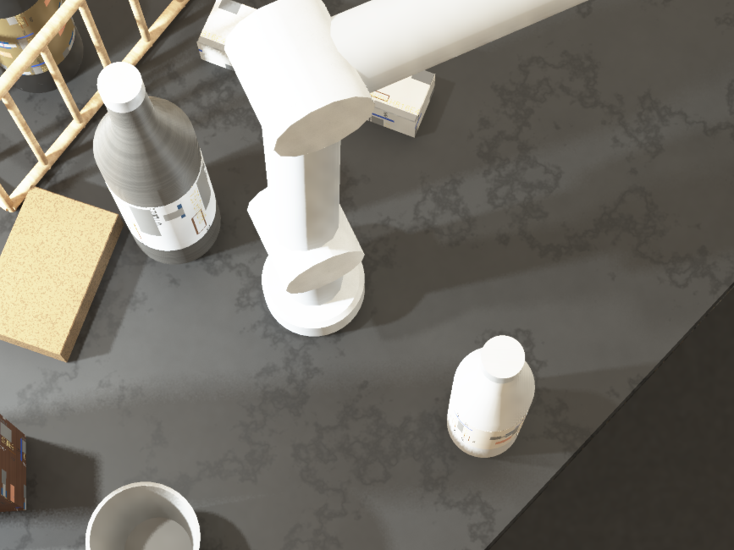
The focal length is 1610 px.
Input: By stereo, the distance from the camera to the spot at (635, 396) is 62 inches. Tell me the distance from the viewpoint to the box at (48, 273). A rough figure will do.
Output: Around 40 inches
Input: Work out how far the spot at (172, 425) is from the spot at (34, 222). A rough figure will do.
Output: Around 6 inches
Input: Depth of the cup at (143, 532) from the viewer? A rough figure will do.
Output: Around 39 inches
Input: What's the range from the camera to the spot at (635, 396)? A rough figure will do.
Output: 62 inches
